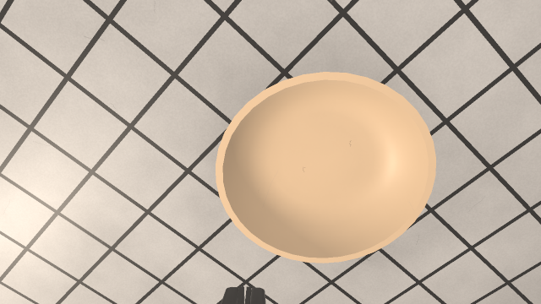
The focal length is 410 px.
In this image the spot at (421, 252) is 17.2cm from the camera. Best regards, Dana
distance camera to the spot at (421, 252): 17.2cm
